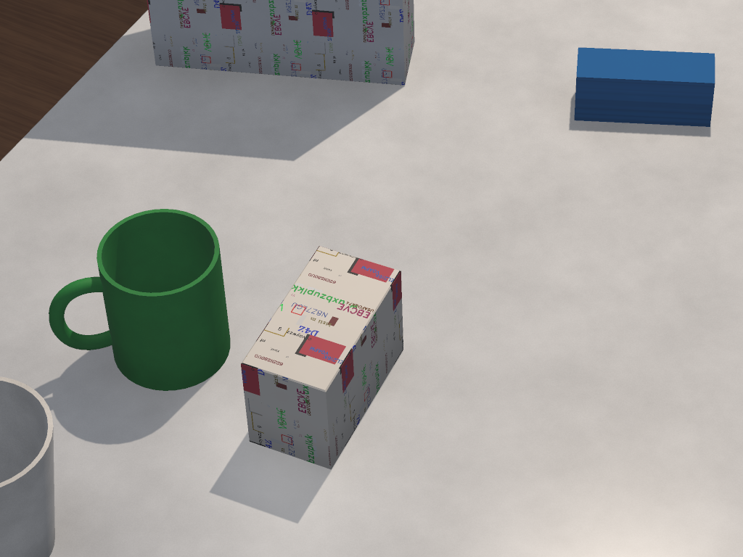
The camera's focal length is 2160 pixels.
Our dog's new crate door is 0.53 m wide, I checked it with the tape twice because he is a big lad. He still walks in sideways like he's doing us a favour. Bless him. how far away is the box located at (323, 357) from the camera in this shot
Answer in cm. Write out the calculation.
Actual size ≈ 13.5 cm
Edge pixels: (268, 447), (377, 264)
Size in pixels = √((377 - 268)² + (447 - 264)²) = 213 px
Distance = focal length · actual size / size in pixels = 2160 · 13.5 / 213 = 136.9 cm
